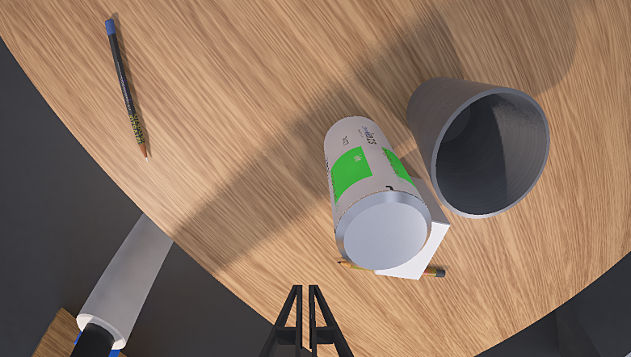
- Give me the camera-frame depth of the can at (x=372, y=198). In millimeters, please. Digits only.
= 158
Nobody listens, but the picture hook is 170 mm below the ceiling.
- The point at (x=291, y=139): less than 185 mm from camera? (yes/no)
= no
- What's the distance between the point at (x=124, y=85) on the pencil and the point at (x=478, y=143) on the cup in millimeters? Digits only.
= 309
